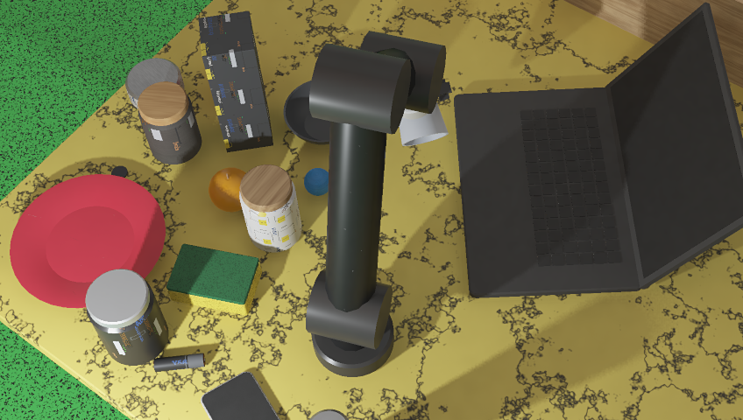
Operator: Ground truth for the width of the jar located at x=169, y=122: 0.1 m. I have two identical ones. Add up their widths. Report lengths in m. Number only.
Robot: 0.2
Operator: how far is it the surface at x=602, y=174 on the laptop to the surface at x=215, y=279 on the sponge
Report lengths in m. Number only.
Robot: 0.75
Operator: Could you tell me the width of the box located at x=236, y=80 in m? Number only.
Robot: 0.09
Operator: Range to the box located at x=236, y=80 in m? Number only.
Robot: 2.07
